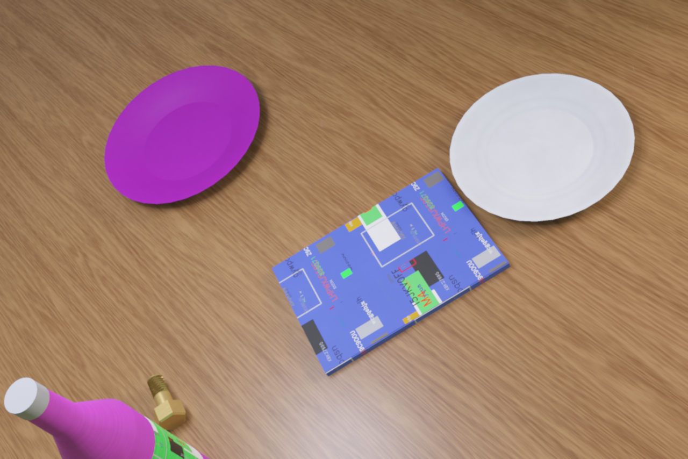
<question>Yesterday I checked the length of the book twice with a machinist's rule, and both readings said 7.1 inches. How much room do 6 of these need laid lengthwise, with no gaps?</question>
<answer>That would be 42.6 inches.</answer>
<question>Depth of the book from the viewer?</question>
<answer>It's 28.9 inches away.</answer>
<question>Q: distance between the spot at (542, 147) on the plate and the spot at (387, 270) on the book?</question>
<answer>Straight line: 7.1 inches.</answer>
